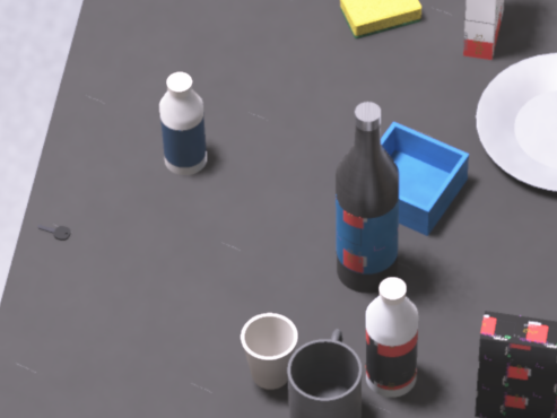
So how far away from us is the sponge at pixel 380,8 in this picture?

Somewhere near 3.38 metres.

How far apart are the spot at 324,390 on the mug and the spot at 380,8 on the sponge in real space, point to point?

Approximately 0.6 metres.

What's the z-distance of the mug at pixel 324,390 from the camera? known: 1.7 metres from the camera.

1.7 metres, going by the figure you gave.

